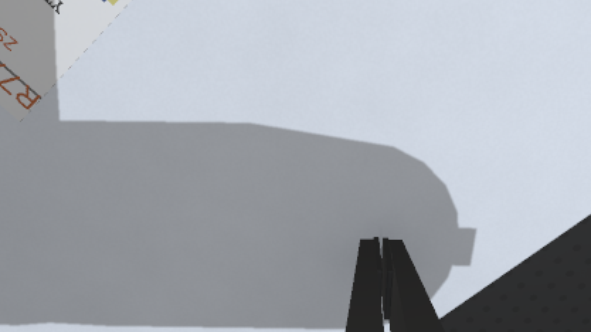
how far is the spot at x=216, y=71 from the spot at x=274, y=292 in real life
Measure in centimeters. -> 6.7 centimetres
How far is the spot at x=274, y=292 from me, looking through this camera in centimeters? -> 13.4 centimetres
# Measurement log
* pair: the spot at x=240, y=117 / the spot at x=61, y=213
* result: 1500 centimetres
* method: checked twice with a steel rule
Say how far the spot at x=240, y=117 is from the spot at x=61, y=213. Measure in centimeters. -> That 1500 centimetres doesn't fit this picture. I'd estimate 5.9 centimetres.
